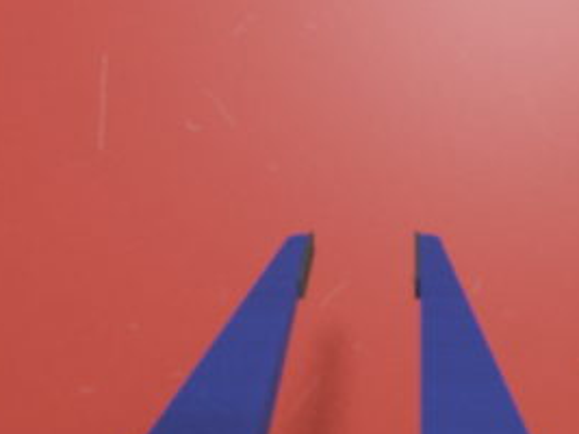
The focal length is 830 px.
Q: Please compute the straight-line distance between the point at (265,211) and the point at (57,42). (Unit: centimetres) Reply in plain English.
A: Roughly 7.4 centimeters.
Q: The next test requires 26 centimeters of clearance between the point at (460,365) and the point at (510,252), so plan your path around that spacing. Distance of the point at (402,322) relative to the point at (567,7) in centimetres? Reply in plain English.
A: roughly 10 centimeters
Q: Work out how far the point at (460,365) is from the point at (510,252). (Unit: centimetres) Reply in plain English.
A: About 12.1 centimeters, straight-line.
